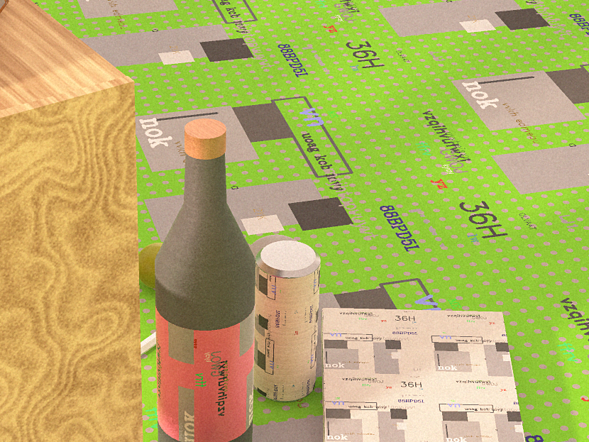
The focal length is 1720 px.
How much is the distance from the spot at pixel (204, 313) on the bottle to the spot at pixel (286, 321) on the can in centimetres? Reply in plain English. I get 14 cm.
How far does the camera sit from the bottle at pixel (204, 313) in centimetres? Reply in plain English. About 127 cm.
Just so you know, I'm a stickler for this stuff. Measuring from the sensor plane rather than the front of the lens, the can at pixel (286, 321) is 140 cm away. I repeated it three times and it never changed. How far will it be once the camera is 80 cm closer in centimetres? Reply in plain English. Going by the figure you gave, it's 60 cm.
